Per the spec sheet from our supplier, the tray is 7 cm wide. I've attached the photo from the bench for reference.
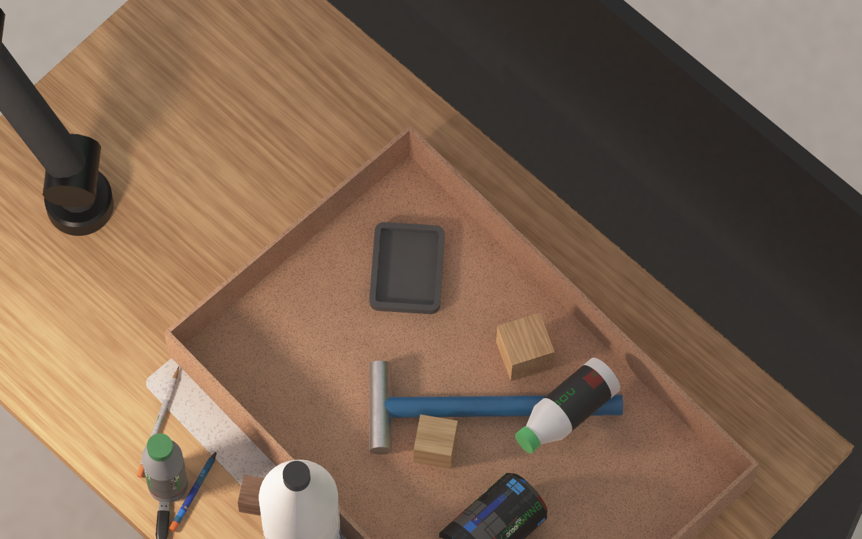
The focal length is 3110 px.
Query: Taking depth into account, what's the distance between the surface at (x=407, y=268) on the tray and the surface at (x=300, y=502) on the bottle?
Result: Straight line: 40 cm.
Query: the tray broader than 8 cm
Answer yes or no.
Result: No.
